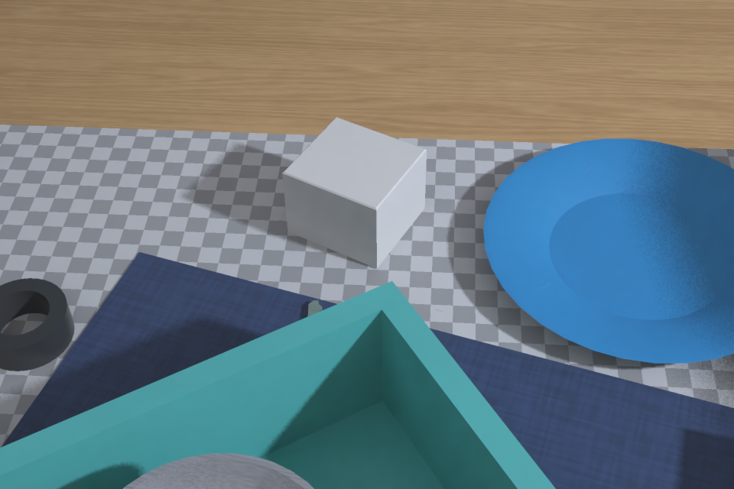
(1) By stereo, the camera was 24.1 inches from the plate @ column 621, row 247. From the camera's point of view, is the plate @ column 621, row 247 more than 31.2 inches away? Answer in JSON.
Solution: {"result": false}
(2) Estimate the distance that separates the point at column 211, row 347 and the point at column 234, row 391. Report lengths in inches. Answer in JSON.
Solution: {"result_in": 4}
